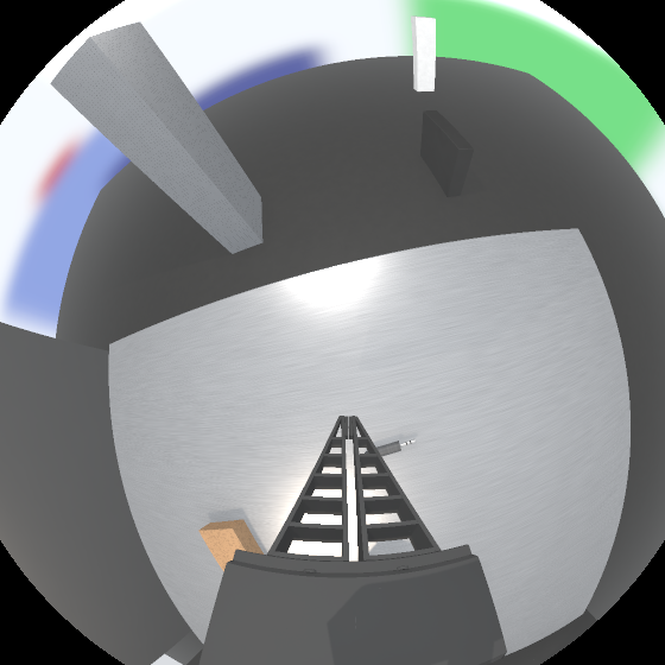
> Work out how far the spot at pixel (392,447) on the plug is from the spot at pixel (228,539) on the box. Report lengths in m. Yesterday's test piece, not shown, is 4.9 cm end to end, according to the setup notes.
The segment joining the spot at pixel (392,447) on the plug and the spot at pixel (228,539) on the box has a length of 0.199 metres.
